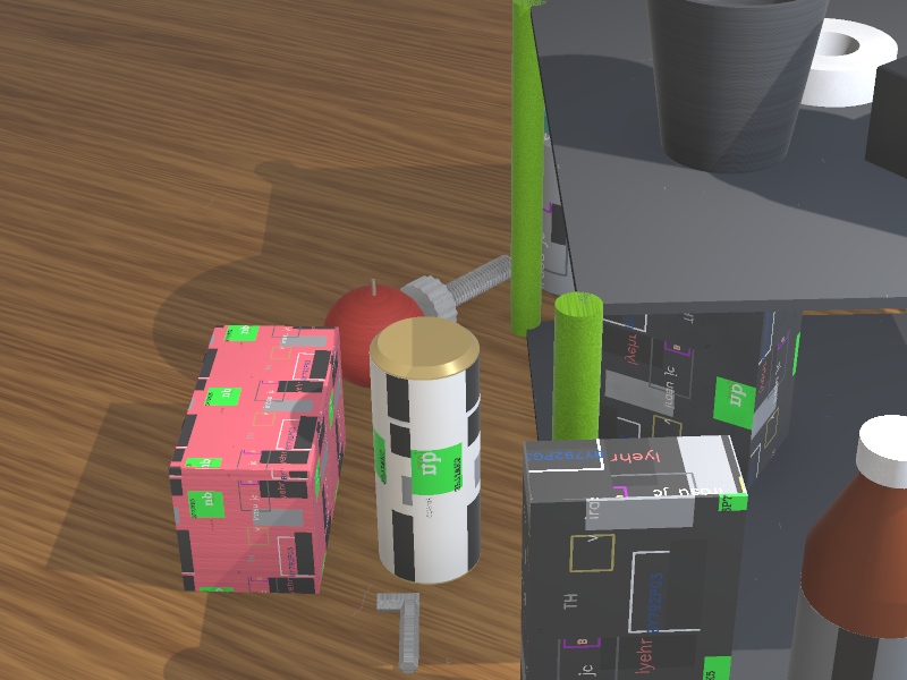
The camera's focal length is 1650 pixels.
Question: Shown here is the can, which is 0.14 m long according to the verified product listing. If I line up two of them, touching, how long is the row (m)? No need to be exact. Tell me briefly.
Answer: That comes to 0.28 m.

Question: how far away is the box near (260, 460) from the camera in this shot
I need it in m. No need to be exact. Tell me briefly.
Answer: That's 0.81 m.

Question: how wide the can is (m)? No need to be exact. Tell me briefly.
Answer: 0.05 m wide.

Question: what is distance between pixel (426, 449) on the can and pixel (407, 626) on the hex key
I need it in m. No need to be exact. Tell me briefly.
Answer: I get 0.09 m.

